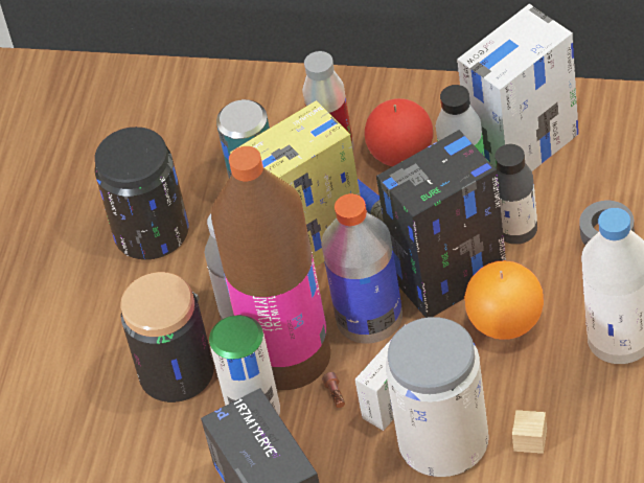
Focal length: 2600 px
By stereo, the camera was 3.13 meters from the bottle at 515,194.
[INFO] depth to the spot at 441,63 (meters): 3.72
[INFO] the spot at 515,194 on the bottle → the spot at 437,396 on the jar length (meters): 0.36
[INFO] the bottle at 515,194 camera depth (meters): 3.13
